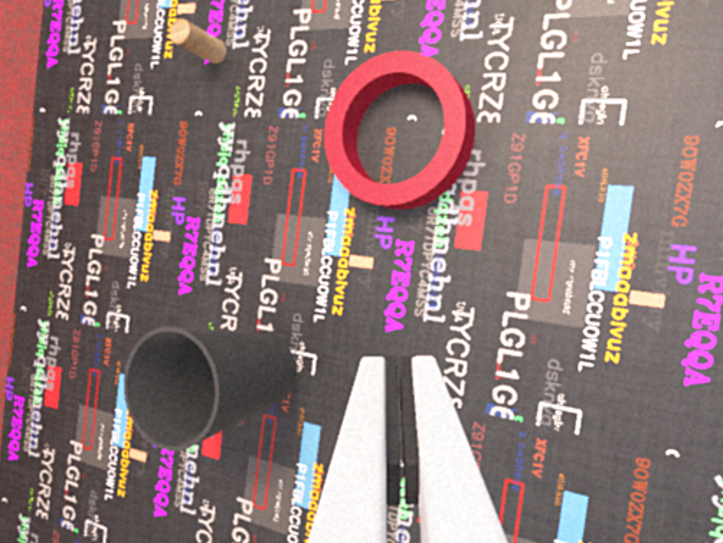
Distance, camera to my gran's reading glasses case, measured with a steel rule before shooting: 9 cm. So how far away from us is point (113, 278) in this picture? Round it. 55 cm
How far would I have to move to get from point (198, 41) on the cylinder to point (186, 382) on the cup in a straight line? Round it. 26 cm
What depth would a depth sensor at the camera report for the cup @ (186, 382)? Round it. 44 cm
